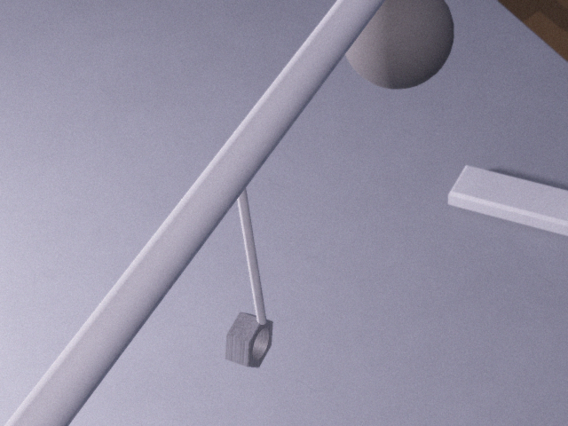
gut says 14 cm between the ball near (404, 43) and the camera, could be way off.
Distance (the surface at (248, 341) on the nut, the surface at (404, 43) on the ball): 11.5 cm
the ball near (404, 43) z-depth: 47.7 cm
